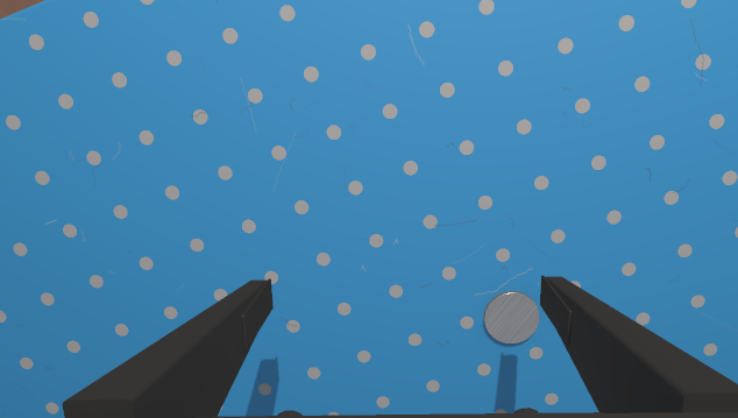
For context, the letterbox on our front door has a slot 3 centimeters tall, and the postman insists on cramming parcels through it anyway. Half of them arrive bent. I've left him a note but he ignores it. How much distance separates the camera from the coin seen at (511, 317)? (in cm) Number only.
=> 17.8
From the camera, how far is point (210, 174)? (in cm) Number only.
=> 17.8
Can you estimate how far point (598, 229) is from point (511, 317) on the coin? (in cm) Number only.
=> 4.7
